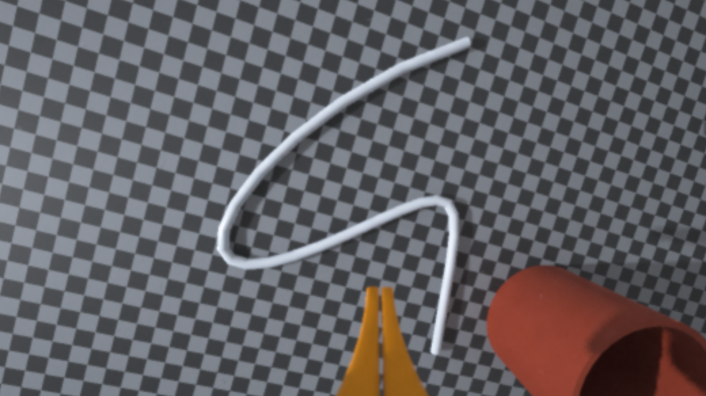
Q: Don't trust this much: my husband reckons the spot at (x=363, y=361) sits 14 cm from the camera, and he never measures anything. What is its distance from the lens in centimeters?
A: 8.6 cm
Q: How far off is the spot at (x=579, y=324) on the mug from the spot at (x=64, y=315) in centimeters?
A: 25.6 cm
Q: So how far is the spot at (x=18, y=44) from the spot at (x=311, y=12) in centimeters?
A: 14 cm
